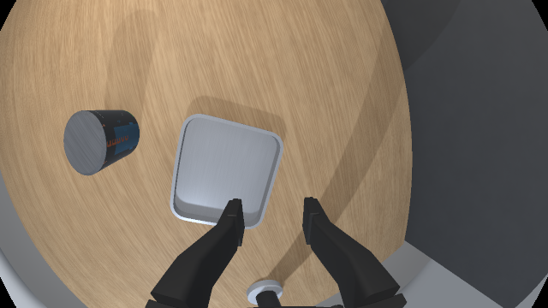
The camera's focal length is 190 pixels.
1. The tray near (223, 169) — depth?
29 cm
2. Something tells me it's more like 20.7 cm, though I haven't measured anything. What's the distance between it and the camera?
29 cm
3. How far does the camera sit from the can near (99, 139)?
13.4 cm
